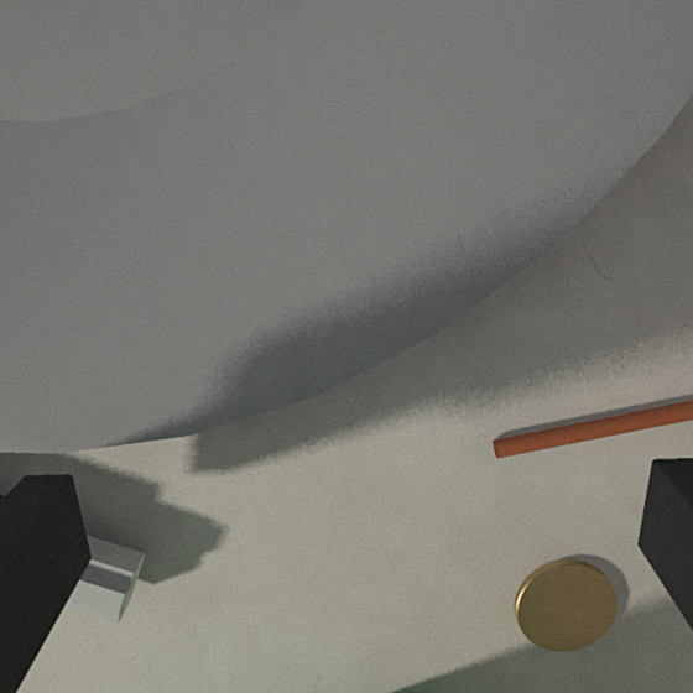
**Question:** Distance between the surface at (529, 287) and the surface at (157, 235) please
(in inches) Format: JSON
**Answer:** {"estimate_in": 2.6}

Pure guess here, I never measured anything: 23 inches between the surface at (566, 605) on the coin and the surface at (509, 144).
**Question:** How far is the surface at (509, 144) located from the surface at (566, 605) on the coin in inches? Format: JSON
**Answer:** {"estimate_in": 3.7}

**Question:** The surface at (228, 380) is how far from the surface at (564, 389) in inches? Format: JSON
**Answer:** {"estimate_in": 2.5}

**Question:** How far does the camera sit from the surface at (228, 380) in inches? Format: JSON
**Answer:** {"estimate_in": 4}

